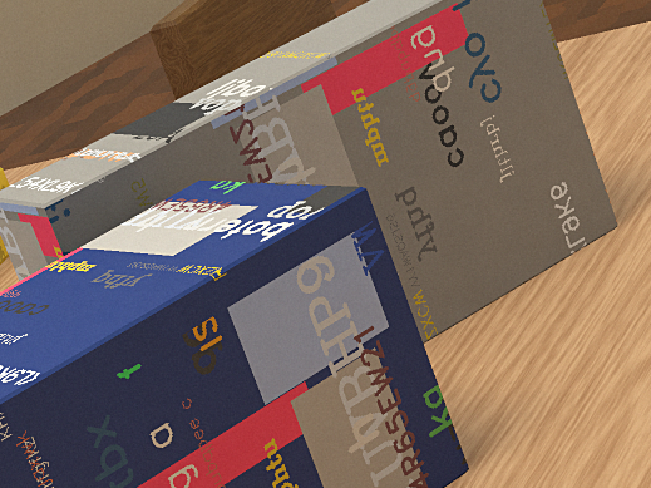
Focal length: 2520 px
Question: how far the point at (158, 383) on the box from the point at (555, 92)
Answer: Estimated: 8.2 inches.

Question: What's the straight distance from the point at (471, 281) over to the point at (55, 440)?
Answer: It's about 7.8 inches.

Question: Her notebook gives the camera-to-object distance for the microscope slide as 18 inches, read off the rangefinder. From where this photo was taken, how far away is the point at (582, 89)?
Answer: About 35.2 inches.

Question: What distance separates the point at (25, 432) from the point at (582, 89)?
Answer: 15.6 inches

